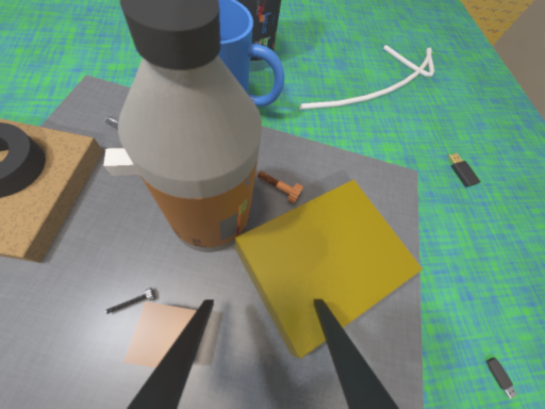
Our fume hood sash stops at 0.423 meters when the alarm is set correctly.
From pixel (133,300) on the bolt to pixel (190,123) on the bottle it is 0.157 meters.
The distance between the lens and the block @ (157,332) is 0.162 meters.
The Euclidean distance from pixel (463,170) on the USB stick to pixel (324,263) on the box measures 0.224 meters.
